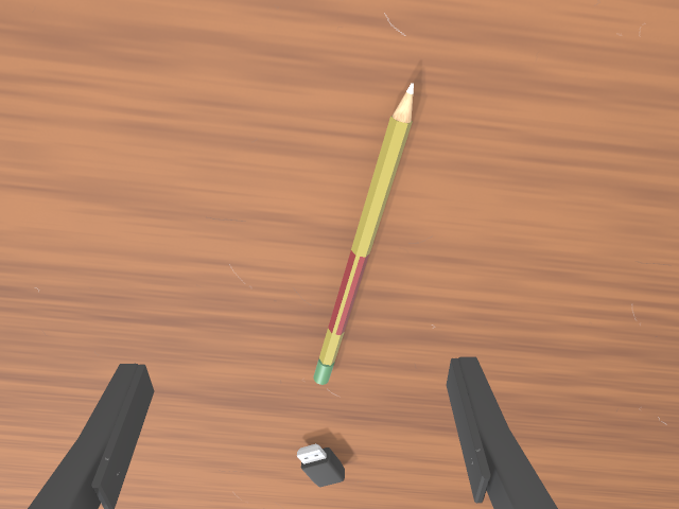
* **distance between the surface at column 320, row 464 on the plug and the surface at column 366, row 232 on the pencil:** 15 cm.
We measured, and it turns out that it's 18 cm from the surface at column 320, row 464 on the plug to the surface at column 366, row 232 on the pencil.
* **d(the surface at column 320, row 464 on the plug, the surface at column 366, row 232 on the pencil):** 18 cm.
